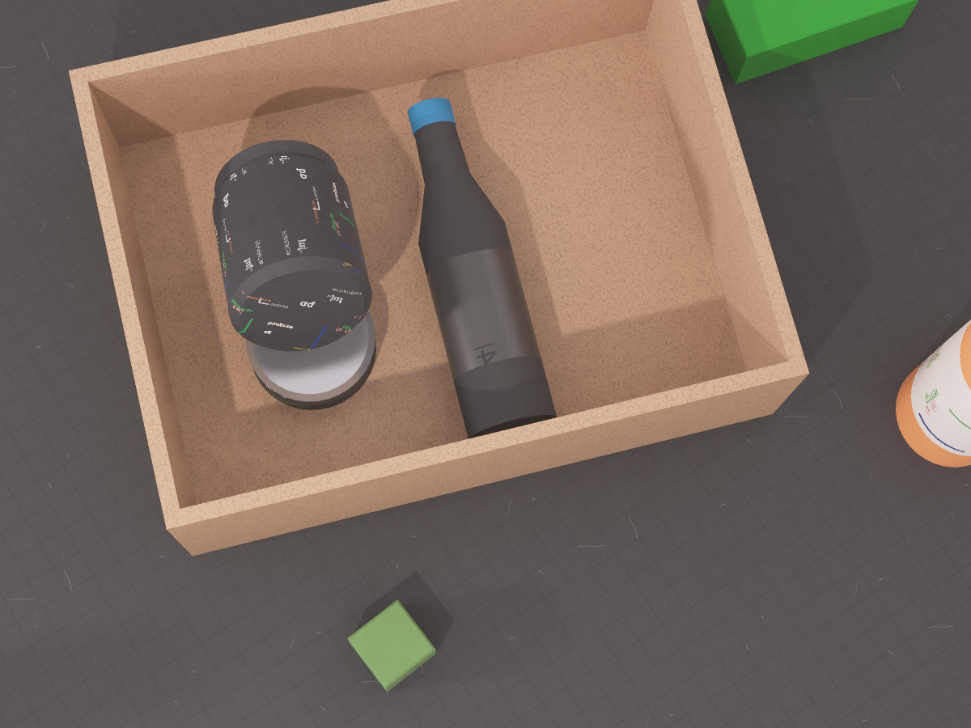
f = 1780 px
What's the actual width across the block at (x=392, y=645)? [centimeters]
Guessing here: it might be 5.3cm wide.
roughly 4cm
